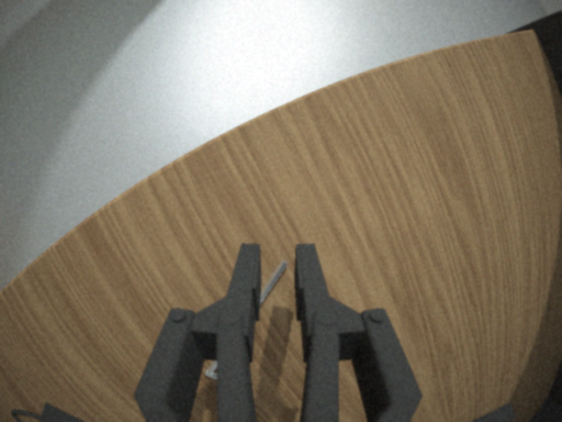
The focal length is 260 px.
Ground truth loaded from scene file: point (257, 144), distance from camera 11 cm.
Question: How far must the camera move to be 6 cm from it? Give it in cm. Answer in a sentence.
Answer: That would be 5 cm.

